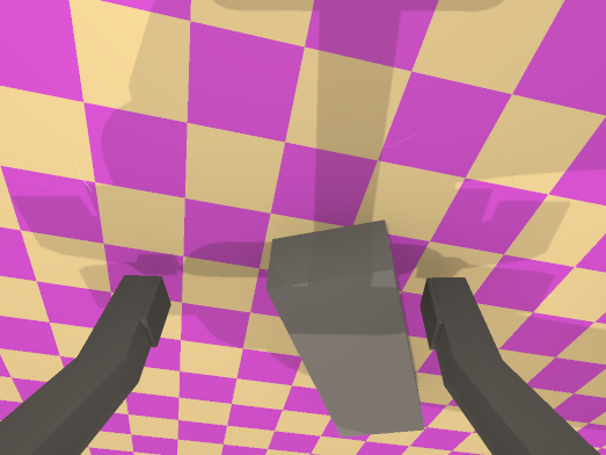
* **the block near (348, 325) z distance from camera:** 0.113m
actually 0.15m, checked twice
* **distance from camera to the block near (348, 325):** 0.15m
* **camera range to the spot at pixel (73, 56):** 0.112m
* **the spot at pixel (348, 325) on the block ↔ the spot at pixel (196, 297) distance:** 0.067m
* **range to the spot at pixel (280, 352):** 0.205m
